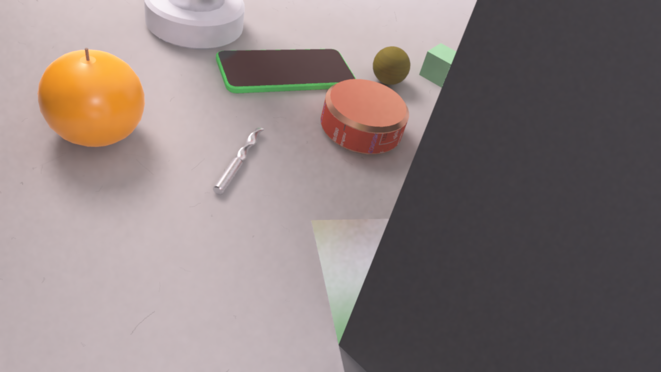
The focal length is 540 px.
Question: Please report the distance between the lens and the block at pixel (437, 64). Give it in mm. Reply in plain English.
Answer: Relative to the camera, the block at pixel (437, 64) sits at a depth of 635 mm.

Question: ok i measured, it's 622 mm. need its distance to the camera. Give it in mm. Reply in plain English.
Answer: The distance from the camera to the block at pixel (437, 64) is 622 mm.

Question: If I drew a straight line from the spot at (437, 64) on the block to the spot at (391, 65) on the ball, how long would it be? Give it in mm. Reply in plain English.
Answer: The segment joining the spot at (437, 64) on the block and the spot at (391, 65) on the ball has a length of 68 mm.

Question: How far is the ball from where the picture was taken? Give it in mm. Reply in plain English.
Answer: In camera coordinates, the ball has a depth of 585 mm.

